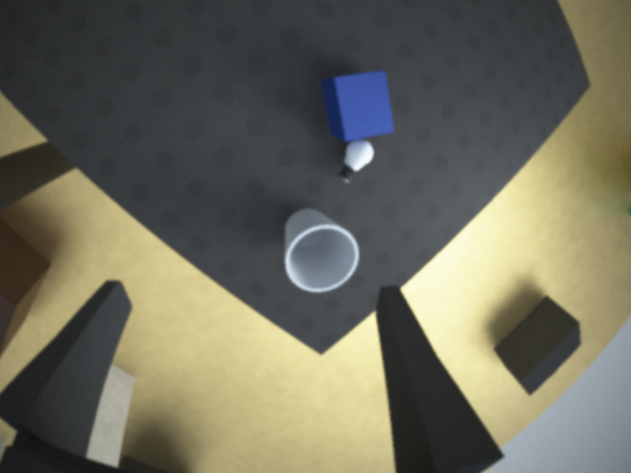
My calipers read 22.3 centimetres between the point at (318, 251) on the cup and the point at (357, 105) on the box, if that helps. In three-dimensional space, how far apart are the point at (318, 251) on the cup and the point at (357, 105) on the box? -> 22.3 centimetres
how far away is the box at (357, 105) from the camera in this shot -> 37 centimetres
